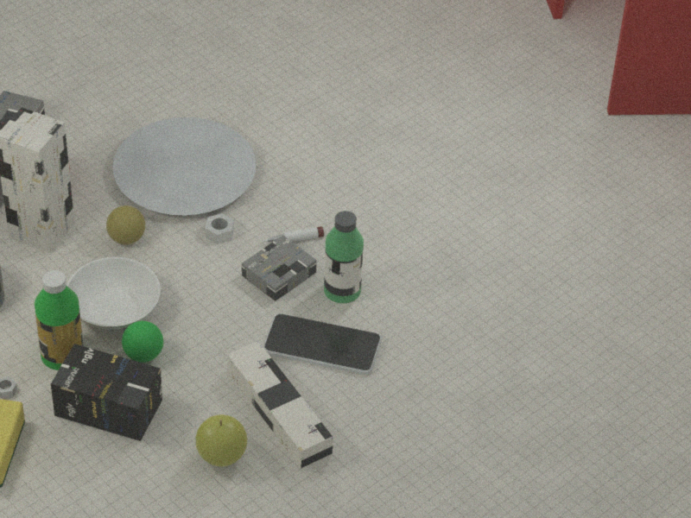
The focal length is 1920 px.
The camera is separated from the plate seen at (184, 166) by 2.89 metres.
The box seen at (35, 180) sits 2.66 metres from the camera.
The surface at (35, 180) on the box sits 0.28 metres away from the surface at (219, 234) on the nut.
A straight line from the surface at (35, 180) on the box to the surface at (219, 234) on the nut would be 0.28 metres long.
